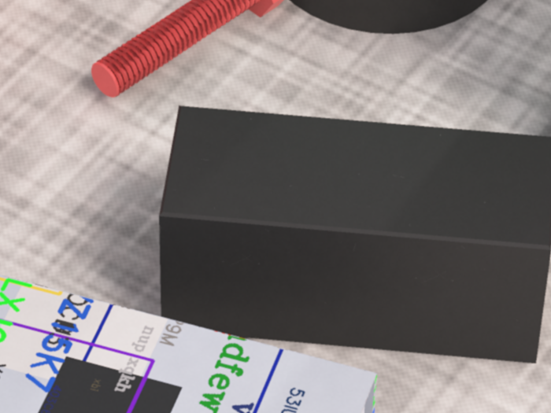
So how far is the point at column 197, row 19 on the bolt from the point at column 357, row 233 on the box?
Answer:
Approx. 5 in.
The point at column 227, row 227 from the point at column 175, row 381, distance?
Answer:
Approx. 1.8 in.
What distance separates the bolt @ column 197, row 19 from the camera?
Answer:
Approx. 31.9 in.
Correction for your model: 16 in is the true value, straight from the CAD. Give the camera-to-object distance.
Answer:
16 in.
